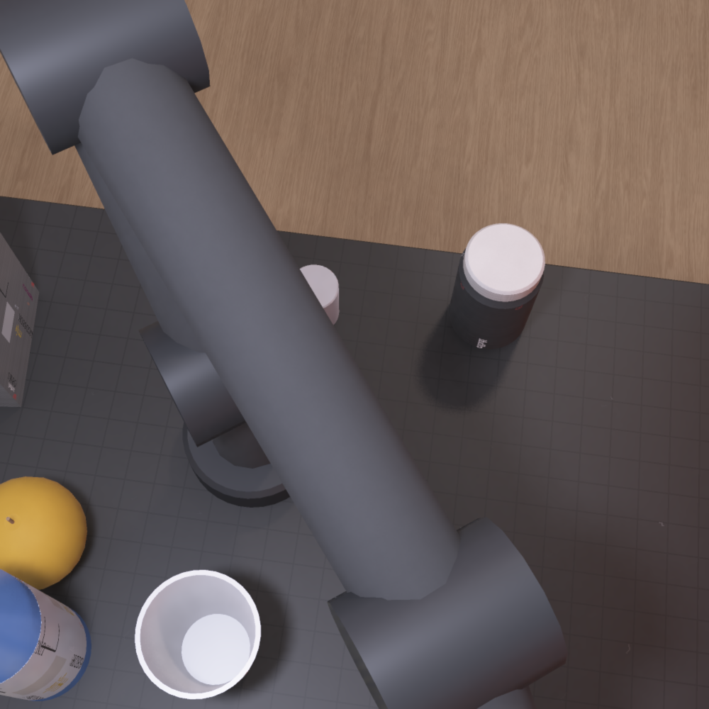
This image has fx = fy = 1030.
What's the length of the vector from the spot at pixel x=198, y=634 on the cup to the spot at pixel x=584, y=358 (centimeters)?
35.6 cm.

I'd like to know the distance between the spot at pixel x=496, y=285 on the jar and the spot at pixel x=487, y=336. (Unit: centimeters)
7.2 cm.

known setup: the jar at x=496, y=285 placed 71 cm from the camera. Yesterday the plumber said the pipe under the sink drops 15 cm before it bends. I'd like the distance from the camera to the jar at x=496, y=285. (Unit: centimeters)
71 cm.

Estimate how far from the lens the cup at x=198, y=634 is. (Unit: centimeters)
71.6 cm.

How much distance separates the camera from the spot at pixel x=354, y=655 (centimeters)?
47.4 cm.

